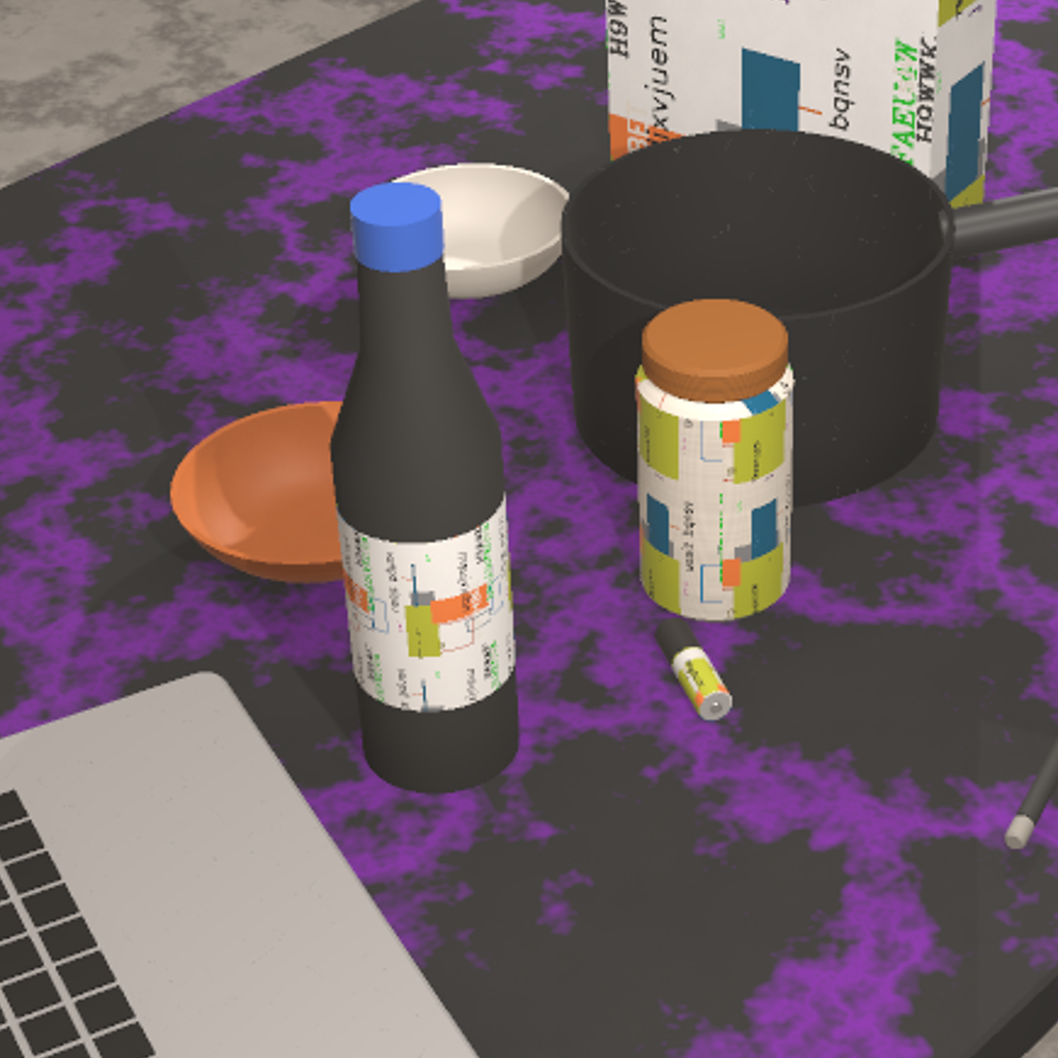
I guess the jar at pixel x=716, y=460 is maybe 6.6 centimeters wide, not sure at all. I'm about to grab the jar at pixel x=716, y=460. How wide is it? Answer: around 5.9 centimeters
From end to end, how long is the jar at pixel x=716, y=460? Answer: around 12.8 centimeters
